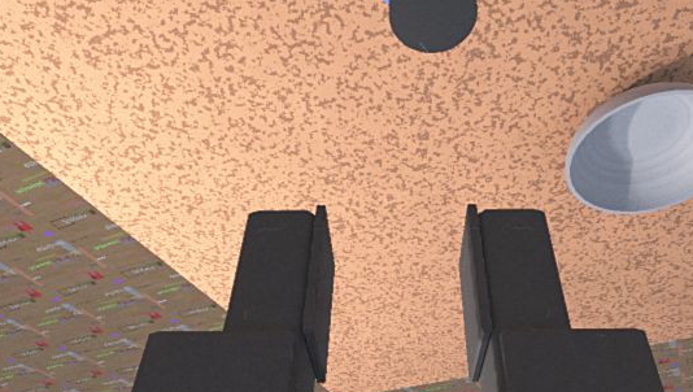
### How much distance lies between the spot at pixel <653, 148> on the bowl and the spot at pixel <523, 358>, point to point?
37 centimetres

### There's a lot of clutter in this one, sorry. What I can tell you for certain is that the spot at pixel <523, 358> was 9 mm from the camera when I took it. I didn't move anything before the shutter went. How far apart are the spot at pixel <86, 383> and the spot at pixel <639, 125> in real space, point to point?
271 centimetres

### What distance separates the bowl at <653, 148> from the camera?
40 centimetres

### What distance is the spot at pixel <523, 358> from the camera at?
I think there's been a mix-up: it looks like 9 centimetres, not 9 mm.

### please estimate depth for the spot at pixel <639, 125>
38 centimetres

